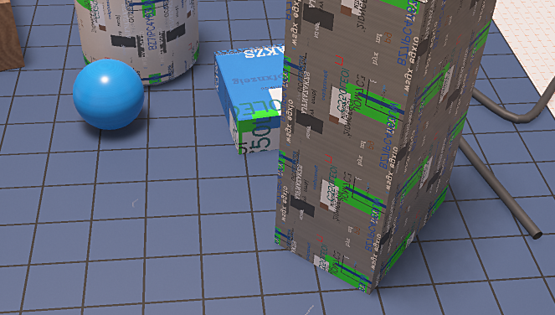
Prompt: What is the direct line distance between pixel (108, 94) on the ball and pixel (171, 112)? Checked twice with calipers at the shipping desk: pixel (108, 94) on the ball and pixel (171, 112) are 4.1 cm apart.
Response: 4.1 cm.

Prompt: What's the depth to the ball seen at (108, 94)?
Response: Approximately 32.4 cm.

